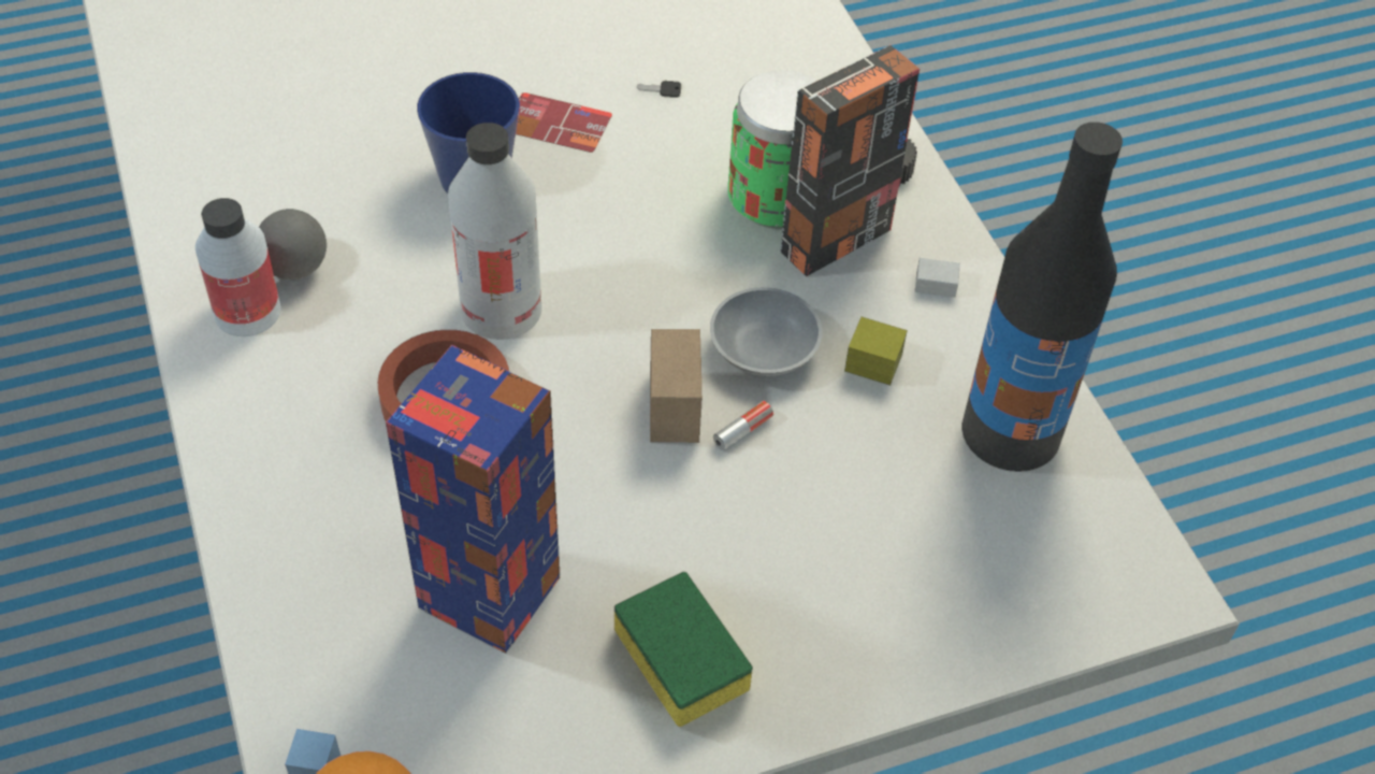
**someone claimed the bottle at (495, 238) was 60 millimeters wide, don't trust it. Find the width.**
63 millimeters.

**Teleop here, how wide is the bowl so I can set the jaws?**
87 millimeters.

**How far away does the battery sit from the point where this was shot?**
1262 millimeters.

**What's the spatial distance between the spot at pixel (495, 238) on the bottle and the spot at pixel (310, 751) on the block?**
392 millimeters.

